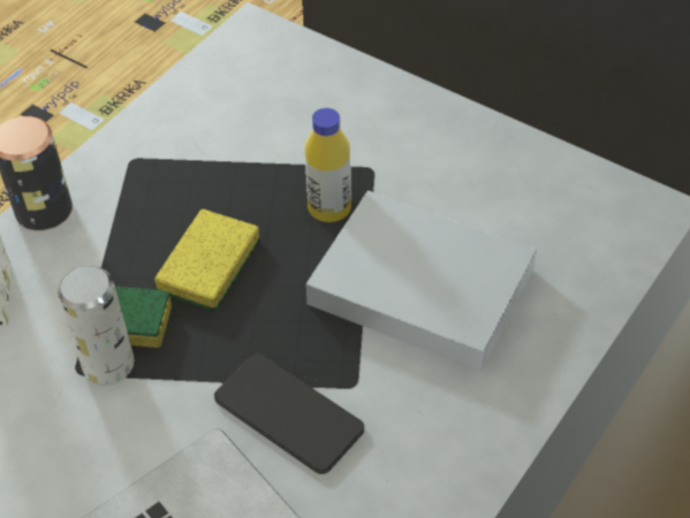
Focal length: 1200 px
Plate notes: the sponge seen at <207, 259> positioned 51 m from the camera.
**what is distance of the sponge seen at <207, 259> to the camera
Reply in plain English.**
It looks closer to 51 in, so I'd double-check that 51 m.

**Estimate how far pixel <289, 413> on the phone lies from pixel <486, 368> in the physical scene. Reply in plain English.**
I'd say 8.2 in.

